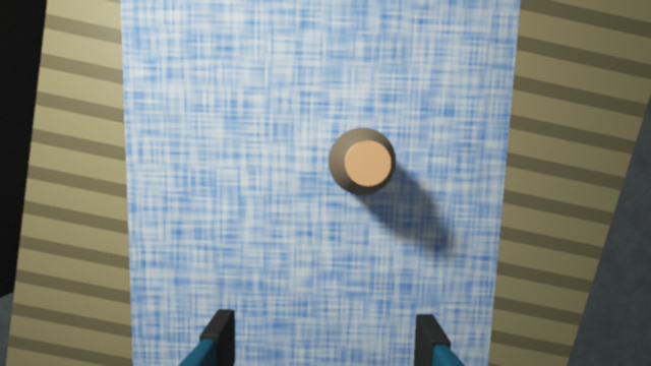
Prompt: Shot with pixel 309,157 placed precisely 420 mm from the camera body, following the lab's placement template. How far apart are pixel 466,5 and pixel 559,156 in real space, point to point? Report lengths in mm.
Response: 232 millimeters

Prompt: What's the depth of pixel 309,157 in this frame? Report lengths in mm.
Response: 420 millimeters

